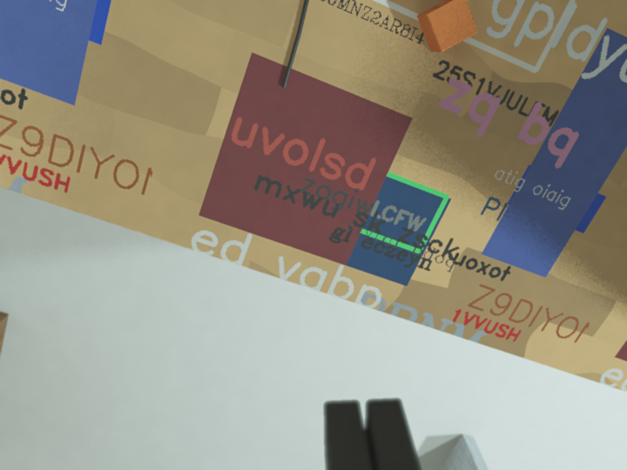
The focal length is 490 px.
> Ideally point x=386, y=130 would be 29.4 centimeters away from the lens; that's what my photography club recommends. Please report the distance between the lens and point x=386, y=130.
Point x=386, y=130 sits about 35.9 centimeters away.
